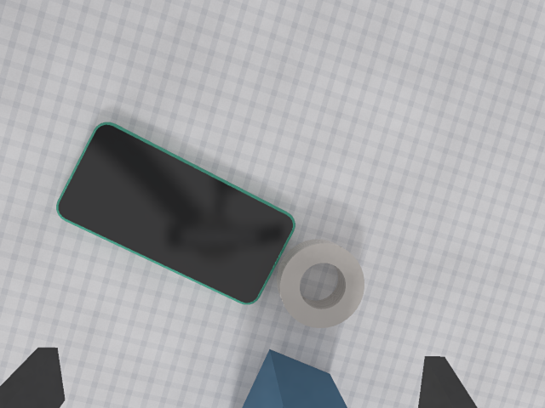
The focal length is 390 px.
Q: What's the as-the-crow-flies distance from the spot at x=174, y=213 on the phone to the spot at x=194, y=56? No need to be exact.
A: 11 cm
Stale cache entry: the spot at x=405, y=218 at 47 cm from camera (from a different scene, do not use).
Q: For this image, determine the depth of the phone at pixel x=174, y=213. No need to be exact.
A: 26 cm
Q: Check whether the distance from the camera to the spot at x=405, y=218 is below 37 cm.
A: Yes
